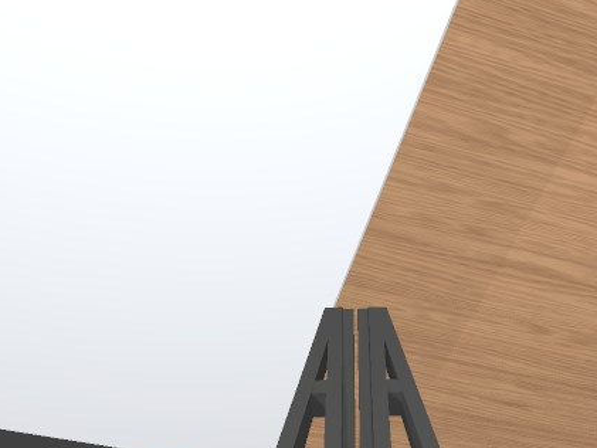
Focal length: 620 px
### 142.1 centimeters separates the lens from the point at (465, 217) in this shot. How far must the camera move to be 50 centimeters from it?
92.1 centimeters

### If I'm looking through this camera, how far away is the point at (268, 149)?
roughly 41.2 centimeters

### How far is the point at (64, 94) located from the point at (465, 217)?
roughly 115.6 centimeters

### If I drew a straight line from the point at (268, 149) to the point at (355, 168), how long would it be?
roughly 5.9 centimeters

